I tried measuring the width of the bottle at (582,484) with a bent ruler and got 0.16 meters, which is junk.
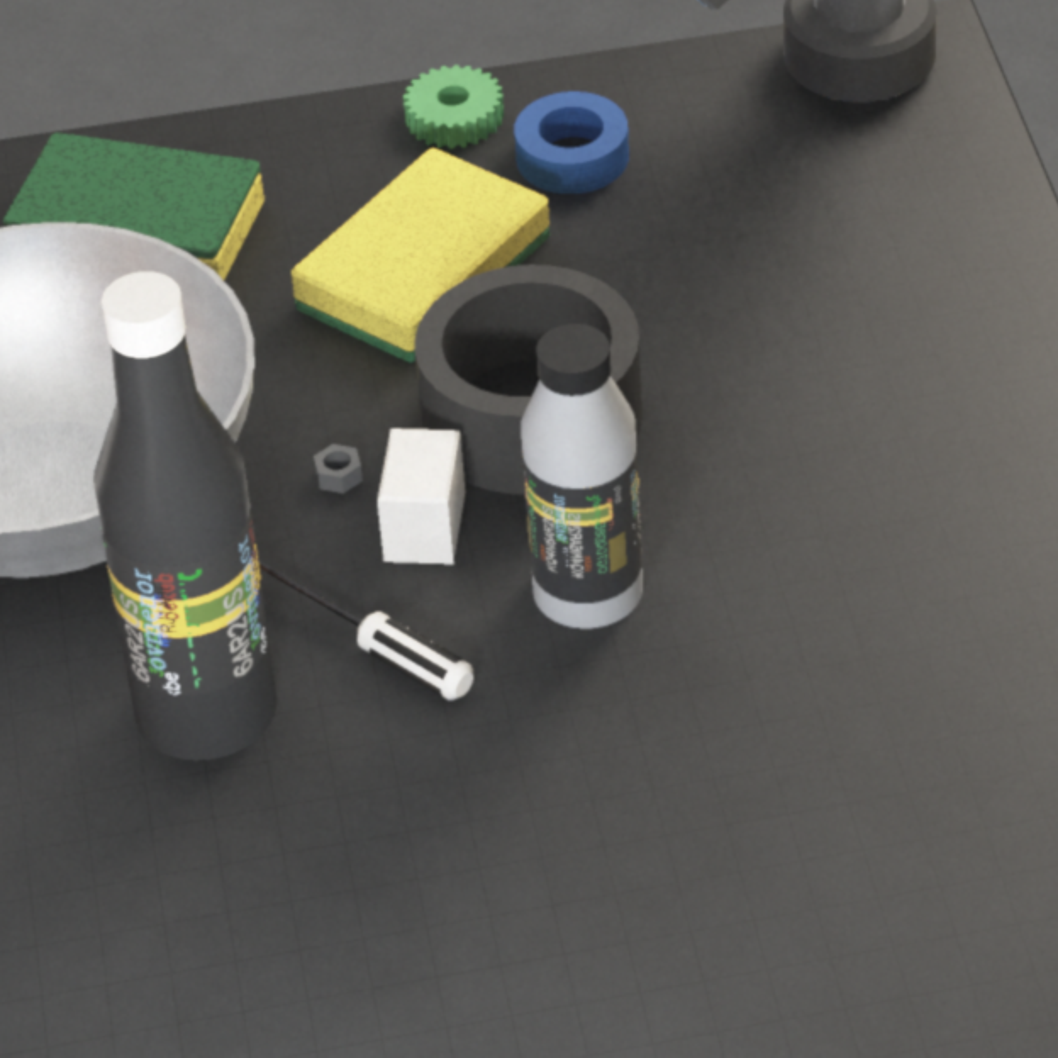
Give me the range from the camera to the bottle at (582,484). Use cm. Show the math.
Actual size ≈ 4.7 cm
Endpoints: (525, 478), (637, 472)
Size in pixels = √((637 - 525)² + (478 - 472)²) = 112 px
Focal length ≈ 3980 px
Depth = focal length · actual size / size in pixels = 3980 · 4.7 / 112 = 167.0 cm
